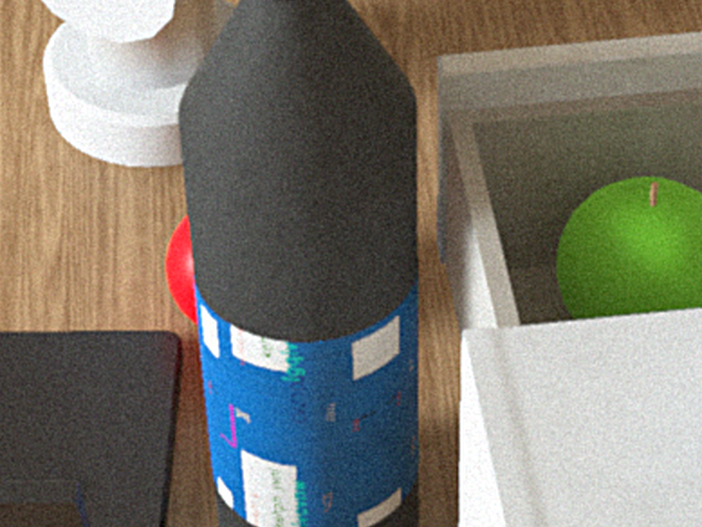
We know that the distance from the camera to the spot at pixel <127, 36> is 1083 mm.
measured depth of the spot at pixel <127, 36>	1083 mm
